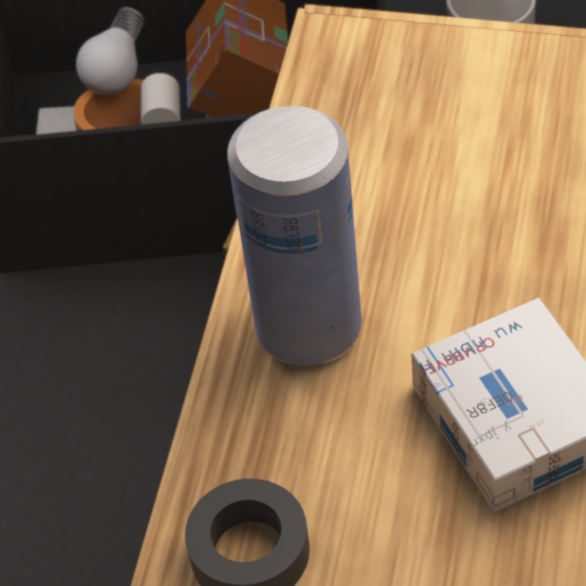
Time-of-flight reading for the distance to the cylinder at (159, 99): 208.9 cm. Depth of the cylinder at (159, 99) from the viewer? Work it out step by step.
Depth = 208.9 cm (as stated)
So the depth is 208.9 cm.
